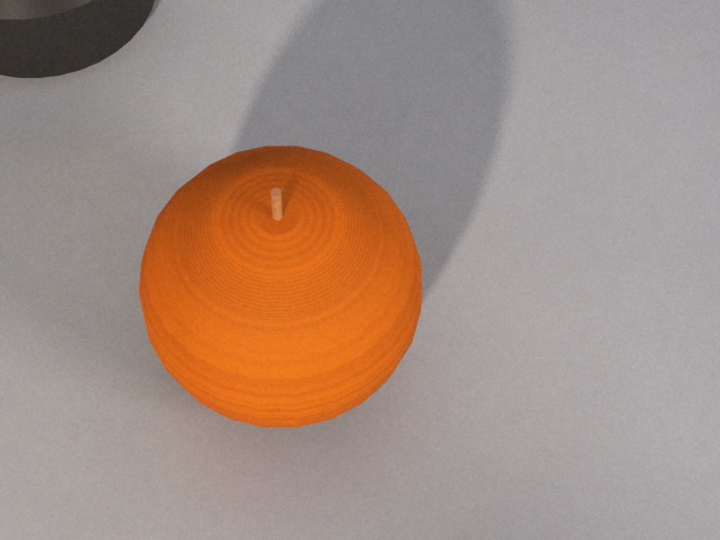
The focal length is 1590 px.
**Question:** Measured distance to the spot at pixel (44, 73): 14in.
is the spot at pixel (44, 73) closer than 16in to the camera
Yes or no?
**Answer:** Yes.

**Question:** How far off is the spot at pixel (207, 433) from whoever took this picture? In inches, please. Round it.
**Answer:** 12in.

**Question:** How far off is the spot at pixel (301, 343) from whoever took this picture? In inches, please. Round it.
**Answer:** 11in.

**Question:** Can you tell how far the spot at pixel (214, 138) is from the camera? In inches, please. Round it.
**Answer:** 14in.

